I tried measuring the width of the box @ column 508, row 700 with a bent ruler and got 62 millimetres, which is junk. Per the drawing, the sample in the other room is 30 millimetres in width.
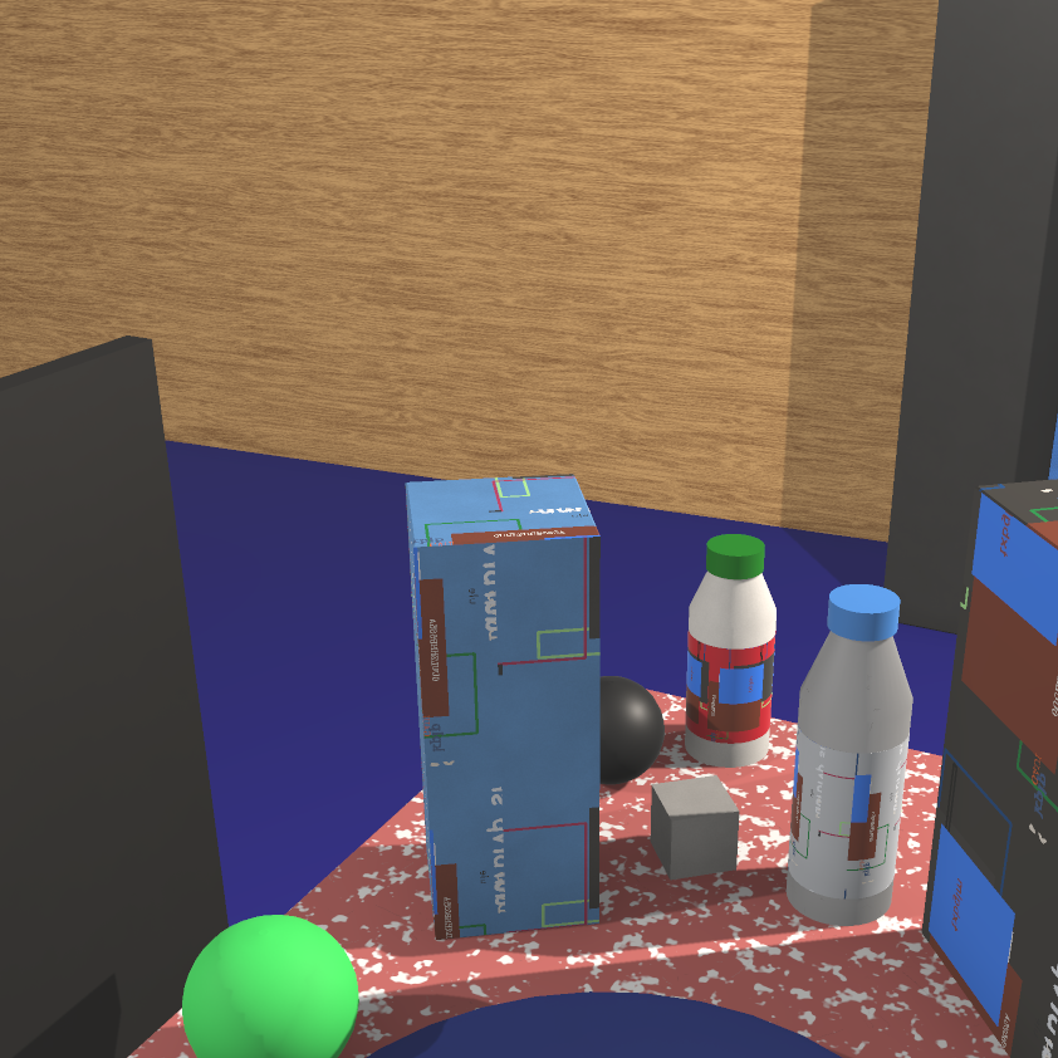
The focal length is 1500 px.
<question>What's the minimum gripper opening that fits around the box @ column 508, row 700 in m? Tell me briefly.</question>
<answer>The box @ column 508, row 700 measures 0.075 m across.</answer>
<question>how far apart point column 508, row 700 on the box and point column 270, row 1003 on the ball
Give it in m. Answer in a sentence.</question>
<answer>The straight-line distance between point column 508, row 700 on the box and point column 270, row 1003 on the ball is 0.154 m.</answer>
